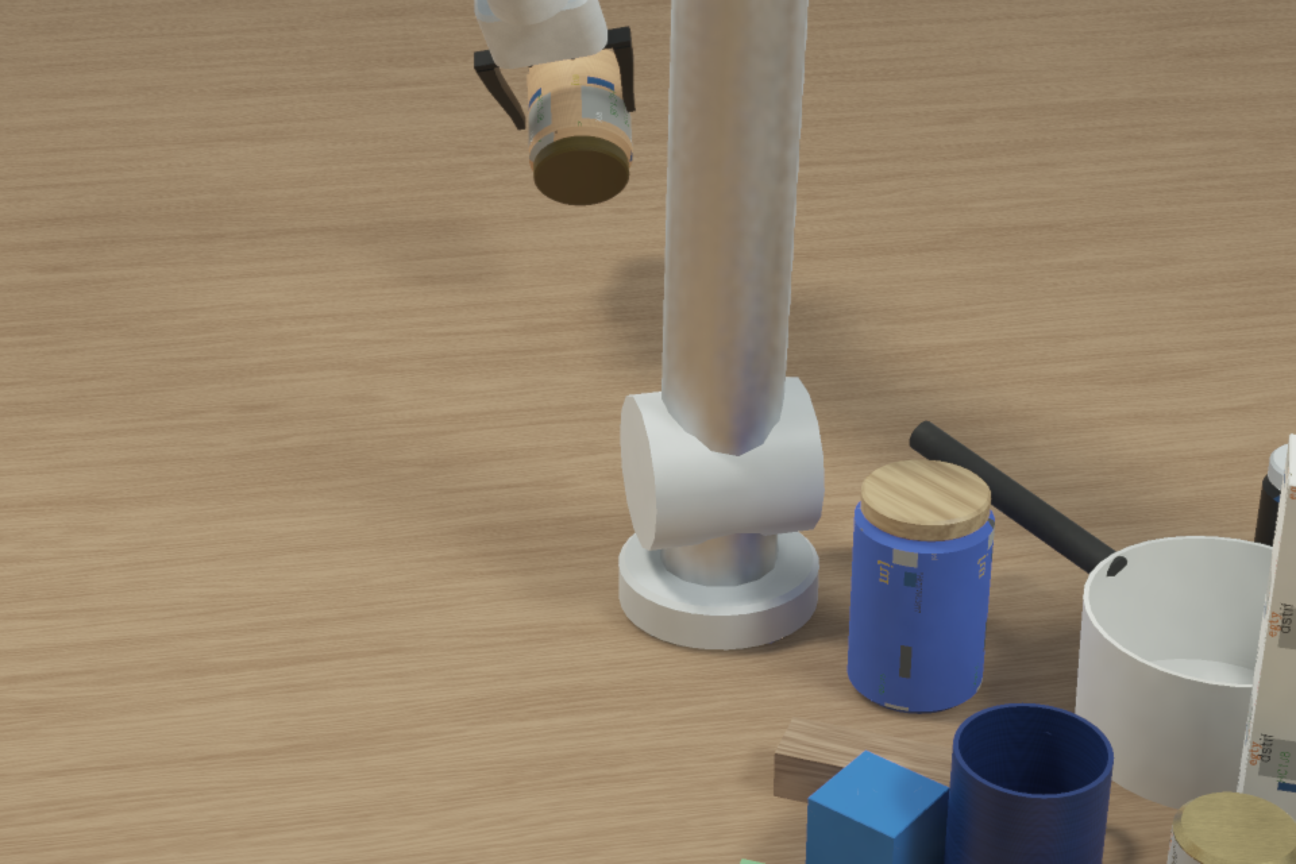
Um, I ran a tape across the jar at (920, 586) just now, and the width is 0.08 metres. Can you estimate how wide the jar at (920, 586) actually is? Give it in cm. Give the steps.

Real span = 8.0 cm (your figure)
So the width is 8.0 cm.
